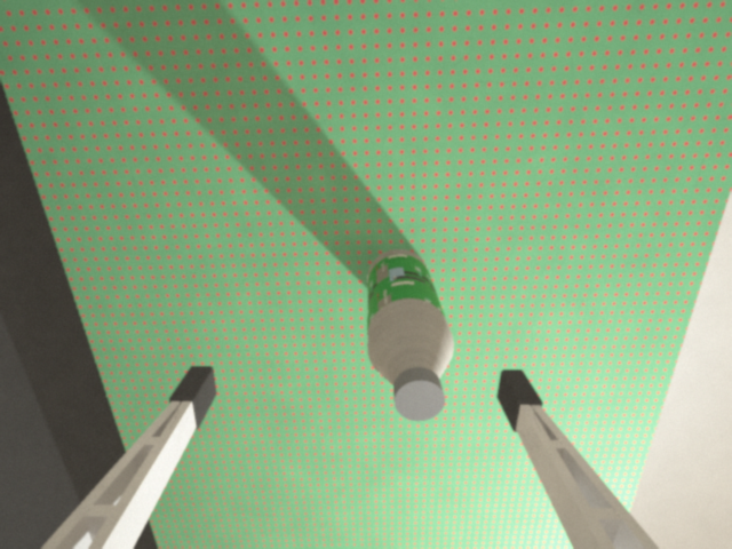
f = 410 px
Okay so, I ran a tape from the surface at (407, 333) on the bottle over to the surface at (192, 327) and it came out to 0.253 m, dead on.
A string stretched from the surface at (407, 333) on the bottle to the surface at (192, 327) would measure 0.253 m.
